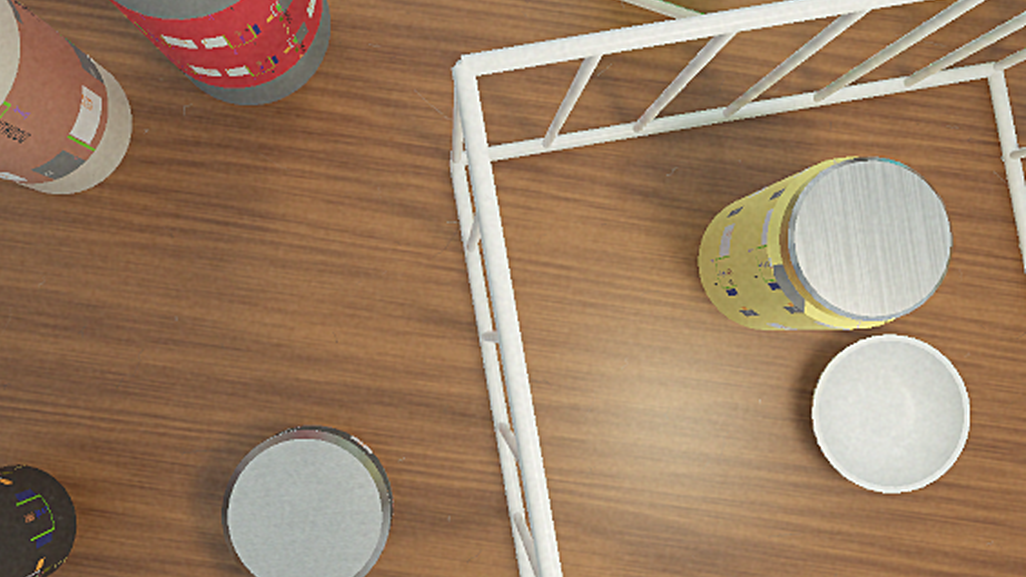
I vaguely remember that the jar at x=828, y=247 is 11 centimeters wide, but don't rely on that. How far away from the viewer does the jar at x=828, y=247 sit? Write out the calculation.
Real span ≈ 6.8 cm
Endpoints: (822, 162), (829, 327)
Span in pixels = √((829 − 822)² + (327 − 162)²) = 165 px
Focal length ≈ 1050 px
Distance from the camera = focal length × real span ÷ span in pixels = 1050 × 6.8 ÷ 165 = 43.3 cm
